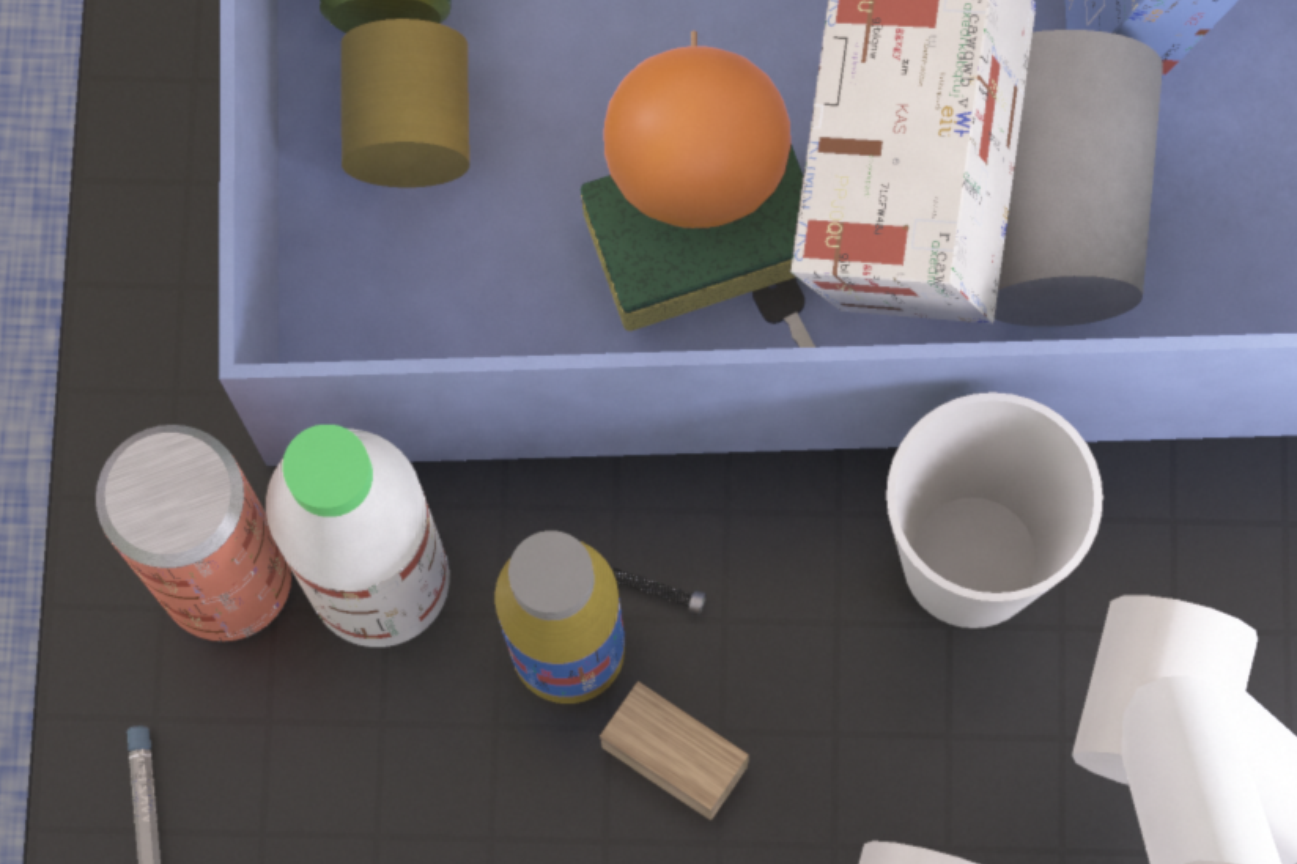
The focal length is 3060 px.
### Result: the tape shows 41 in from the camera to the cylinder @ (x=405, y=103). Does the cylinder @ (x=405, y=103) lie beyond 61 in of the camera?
nope

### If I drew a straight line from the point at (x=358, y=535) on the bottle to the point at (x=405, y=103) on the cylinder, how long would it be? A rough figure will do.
7 in

